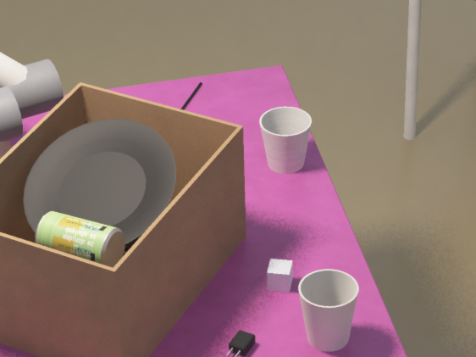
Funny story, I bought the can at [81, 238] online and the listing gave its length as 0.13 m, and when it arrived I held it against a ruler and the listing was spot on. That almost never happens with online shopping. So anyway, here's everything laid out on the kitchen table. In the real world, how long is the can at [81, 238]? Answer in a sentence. It's 0.13 m, as stated.
